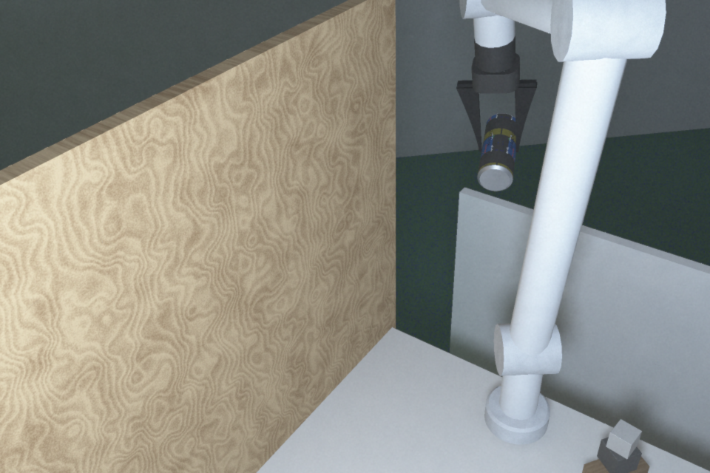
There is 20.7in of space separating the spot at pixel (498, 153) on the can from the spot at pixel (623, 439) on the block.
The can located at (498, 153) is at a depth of 50.8in.
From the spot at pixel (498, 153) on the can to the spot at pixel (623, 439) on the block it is 20.7in.
